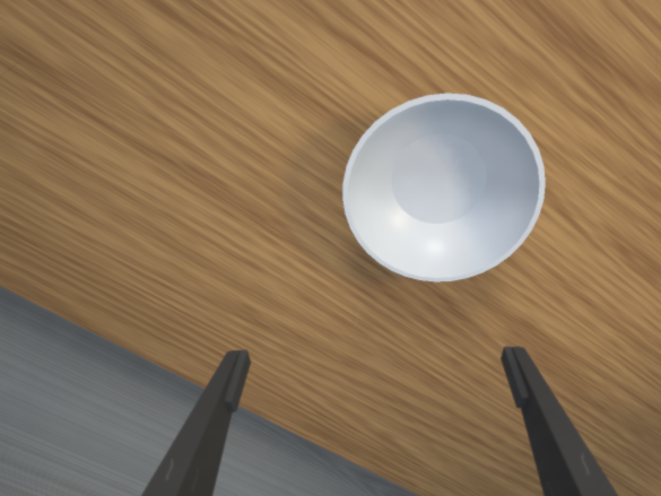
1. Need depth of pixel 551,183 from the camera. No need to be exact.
Approx. 0.24 m
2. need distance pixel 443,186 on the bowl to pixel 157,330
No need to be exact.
Approx. 0.27 m
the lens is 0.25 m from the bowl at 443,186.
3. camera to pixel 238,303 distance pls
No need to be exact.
Approx. 0.34 m
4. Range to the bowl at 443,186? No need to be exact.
0.25 m
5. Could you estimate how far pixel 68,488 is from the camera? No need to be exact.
Approx. 0.47 m
